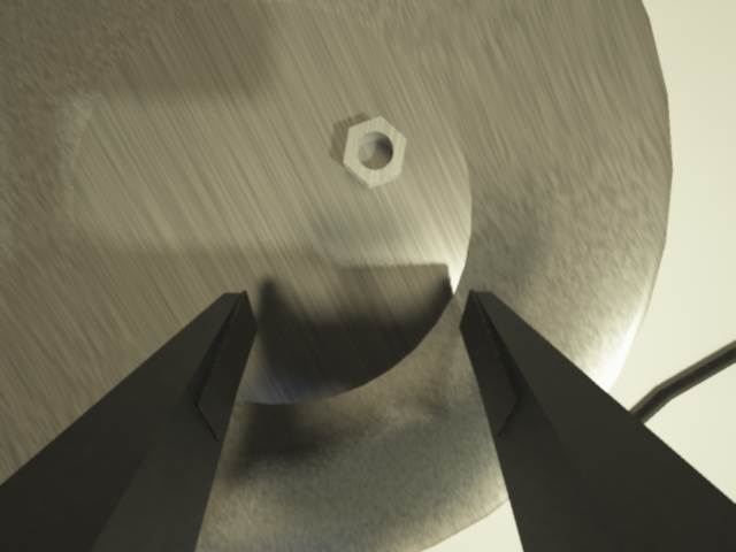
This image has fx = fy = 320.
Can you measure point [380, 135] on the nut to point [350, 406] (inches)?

3.3

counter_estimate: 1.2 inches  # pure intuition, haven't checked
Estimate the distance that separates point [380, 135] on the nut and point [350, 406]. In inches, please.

3.3

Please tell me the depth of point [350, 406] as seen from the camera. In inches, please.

4.1

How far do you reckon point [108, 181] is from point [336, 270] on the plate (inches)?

2.8

